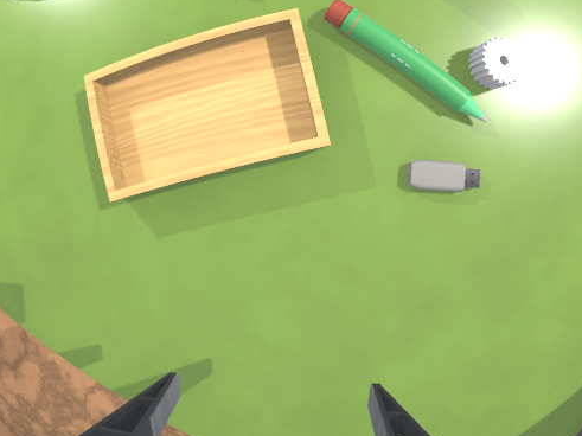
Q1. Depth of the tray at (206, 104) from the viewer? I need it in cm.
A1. approx. 22.6 cm

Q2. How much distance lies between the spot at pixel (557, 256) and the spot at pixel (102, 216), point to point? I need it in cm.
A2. approx. 33.4 cm

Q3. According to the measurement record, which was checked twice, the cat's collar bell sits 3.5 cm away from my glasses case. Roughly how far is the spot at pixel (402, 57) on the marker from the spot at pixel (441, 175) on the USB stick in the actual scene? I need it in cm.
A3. approx. 7.7 cm

